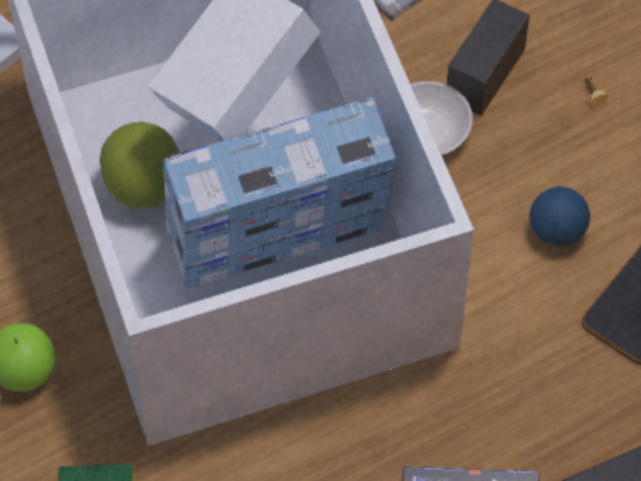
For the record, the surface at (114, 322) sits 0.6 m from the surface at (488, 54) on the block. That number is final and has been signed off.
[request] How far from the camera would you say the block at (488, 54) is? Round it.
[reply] It's 2.8 m away.
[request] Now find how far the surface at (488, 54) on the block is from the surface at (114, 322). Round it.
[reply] It's 0.6 m, as stated.
